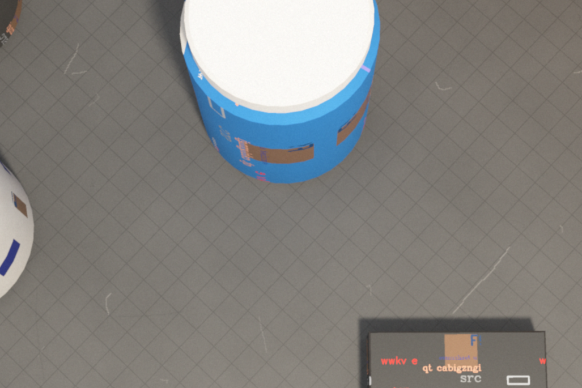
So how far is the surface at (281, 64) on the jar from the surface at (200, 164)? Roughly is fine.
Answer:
6 inches.
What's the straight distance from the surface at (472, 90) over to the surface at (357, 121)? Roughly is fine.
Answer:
4 inches.
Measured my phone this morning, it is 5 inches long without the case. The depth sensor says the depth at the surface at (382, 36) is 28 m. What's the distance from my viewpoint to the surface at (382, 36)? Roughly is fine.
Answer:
It looks closer to 28 inches, so I'd double-check that 28 m.
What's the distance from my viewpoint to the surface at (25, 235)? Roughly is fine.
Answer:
26 inches.
